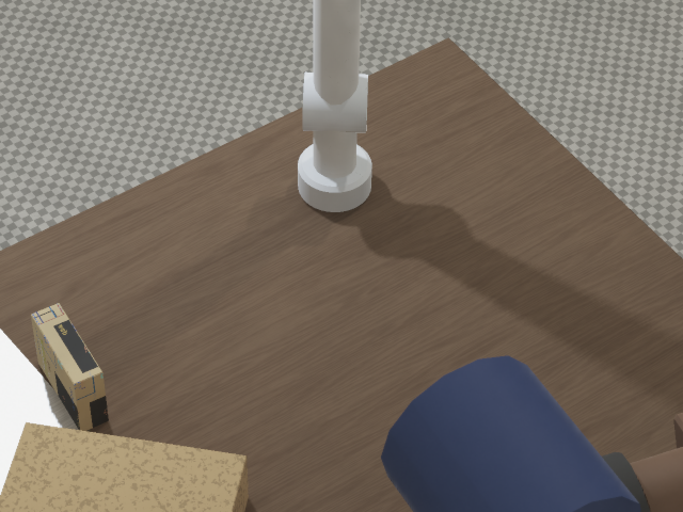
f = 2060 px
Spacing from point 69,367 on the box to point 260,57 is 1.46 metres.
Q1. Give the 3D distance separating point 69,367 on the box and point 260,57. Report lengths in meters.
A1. 1.46 metres

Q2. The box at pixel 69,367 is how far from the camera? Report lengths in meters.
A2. about 1.87 metres

